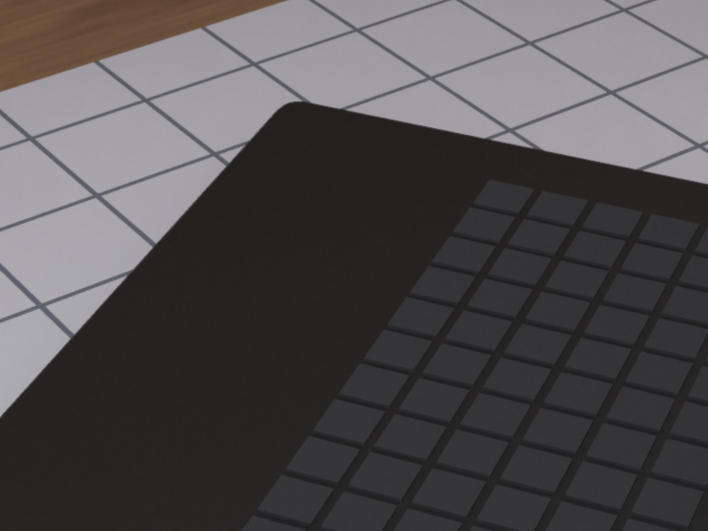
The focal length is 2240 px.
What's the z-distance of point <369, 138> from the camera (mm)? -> 783 mm.
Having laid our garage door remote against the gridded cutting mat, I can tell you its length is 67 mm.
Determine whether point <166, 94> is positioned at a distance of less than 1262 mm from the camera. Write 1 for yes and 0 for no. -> 1
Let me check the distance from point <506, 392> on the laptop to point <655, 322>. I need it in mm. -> 60 mm.
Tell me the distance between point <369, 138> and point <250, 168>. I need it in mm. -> 46 mm.
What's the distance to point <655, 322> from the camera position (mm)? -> 689 mm.
